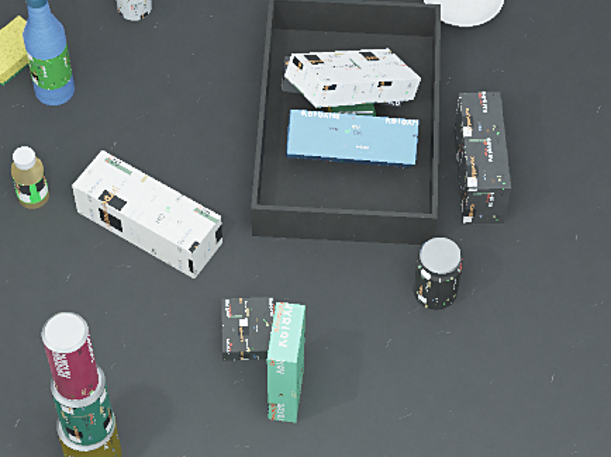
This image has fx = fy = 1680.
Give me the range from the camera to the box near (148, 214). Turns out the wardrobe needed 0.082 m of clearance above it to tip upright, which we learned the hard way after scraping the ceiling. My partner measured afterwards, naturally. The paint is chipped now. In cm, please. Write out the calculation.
True span: about 9.7 cm
Endpoints: (131, 242), (163, 185)
Span in the image = sqrt((163 - 131)^2 + (242 - 185)^2) = 65 px
Distance = focal length * true span / span in the image = 1680 * 9.7 / 65 = 250.7 cm
